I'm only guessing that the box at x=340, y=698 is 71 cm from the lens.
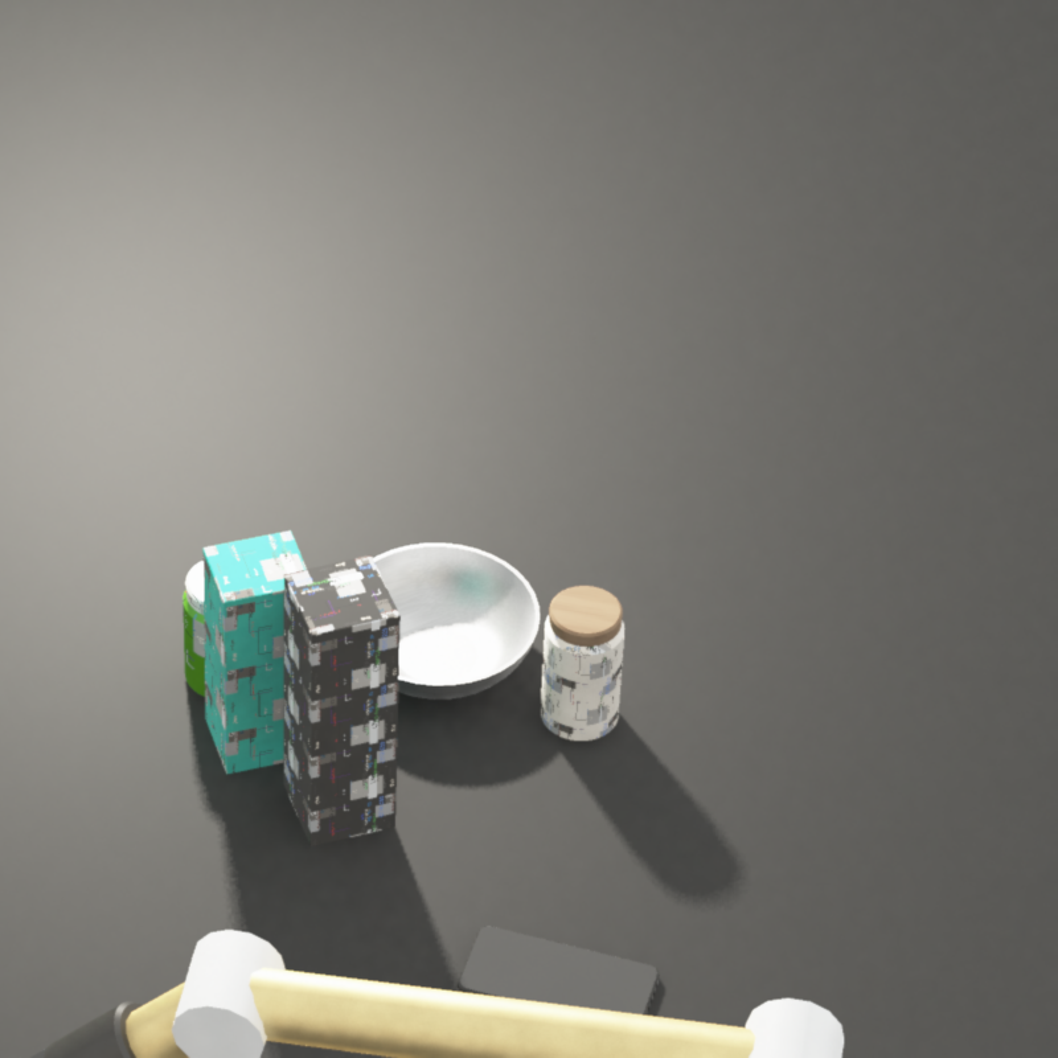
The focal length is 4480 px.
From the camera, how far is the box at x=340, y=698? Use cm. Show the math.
True size ≈ 9.0 cm
Opposite edges: (284, 700), (397, 700)
Size in the image = 397 − 284 = 113 px
Distance = focal length × true size ÷ size in the image = 4480 × 9.0 ÷ 113 = 356.8 cm
